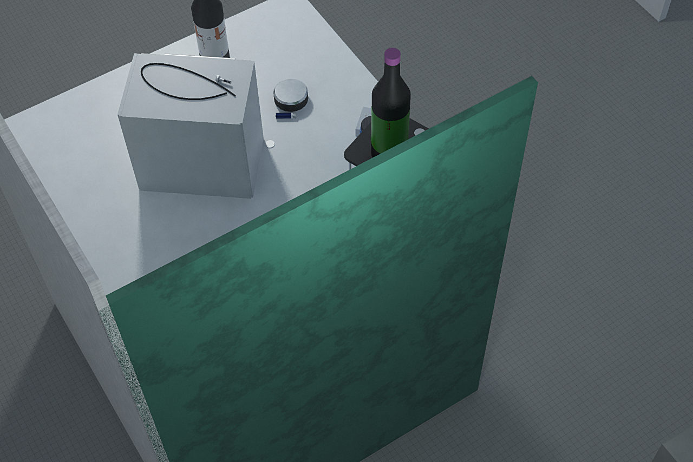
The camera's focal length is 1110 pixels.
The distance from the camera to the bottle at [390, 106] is 7 feet.
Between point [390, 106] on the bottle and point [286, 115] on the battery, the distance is 2.1 feet.
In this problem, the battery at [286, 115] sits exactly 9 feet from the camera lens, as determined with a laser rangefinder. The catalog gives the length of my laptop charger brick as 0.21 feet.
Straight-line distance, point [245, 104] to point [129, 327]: 2.2 feet.
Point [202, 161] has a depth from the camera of 8.3 feet.
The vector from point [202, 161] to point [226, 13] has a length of 5.8 feet.
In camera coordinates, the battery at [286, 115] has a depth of 9 feet.
